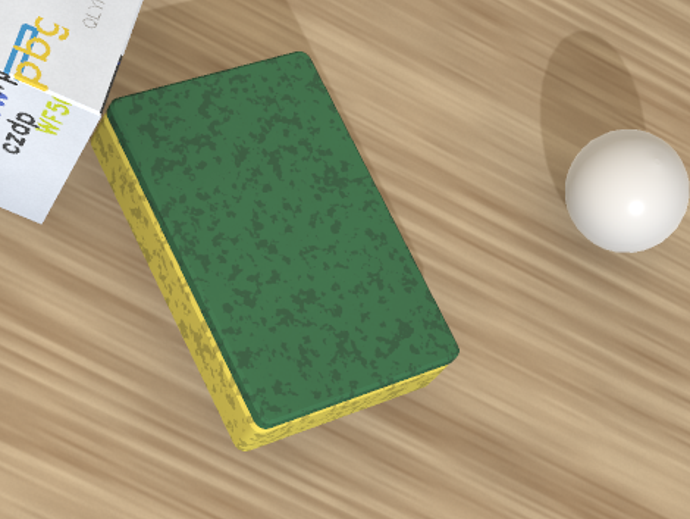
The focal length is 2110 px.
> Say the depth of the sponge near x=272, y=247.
In camera coordinates, the sponge near x=272, y=247 has a depth of 62 centimetres.
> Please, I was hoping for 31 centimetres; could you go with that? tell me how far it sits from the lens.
The distance from the camera to the sponge near x=272, y=247 is 62 centimetres.
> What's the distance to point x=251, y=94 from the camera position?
The depth of point x=251, y=94 is 64.1 centimetres.
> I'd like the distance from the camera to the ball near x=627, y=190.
The ball near x=627, y=190 has a depth from the camera of 66.6 centimetres.
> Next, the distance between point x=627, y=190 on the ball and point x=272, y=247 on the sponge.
Point x=627, y=190 on the ball and point x=272, y=247 on the sponge are 12.1 centimetres apart.
